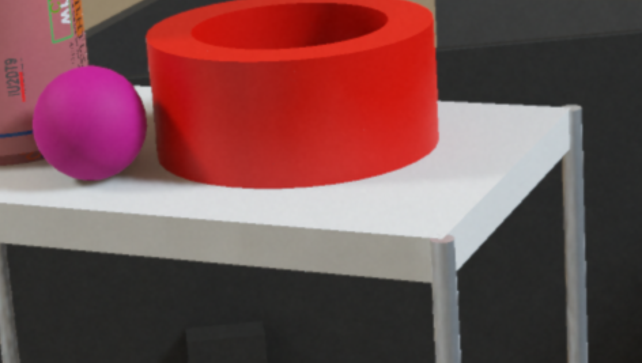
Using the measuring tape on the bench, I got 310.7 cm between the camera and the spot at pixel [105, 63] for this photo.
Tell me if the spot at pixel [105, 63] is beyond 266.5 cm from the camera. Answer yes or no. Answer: Yes.
